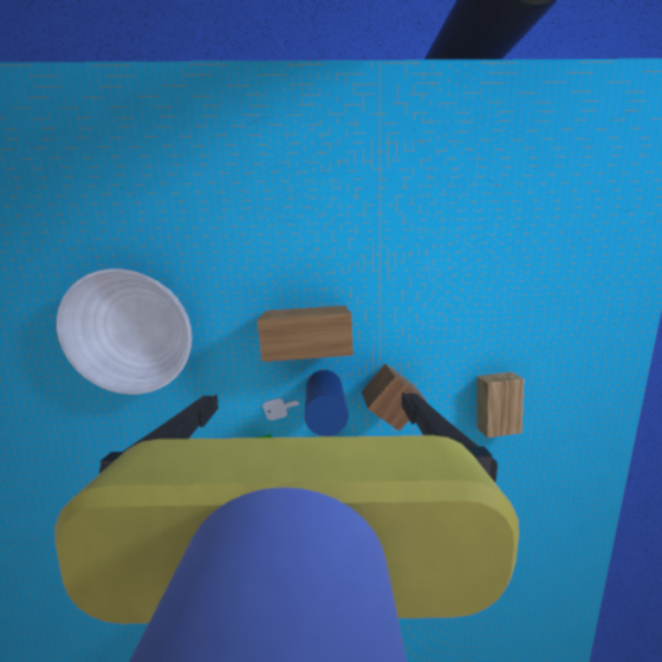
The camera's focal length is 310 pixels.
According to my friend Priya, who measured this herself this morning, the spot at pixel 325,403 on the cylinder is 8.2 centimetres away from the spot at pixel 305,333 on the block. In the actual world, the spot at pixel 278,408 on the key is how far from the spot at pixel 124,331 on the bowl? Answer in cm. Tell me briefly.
22.3 cm
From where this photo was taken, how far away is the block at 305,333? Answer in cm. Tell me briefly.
The depth is 34.5 cm.
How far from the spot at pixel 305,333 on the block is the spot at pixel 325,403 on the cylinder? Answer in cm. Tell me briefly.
Straight line: 8.2 cm.
